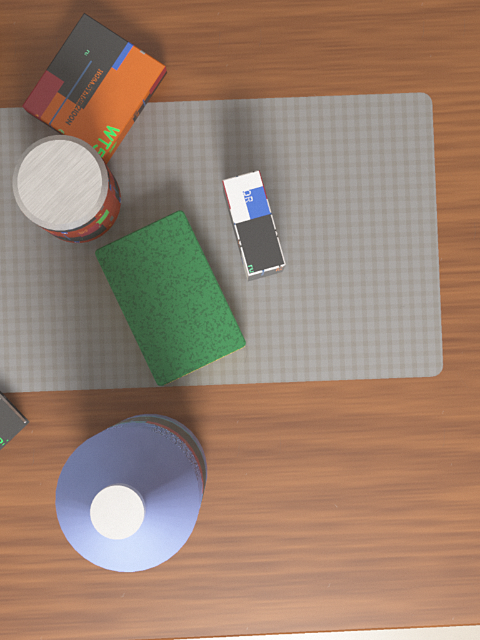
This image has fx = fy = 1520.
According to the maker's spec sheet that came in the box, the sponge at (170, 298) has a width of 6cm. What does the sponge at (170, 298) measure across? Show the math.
Actual size ~ 6.0 cm (from the question)
There's nothing to calculate: the width is 6.0 cm.
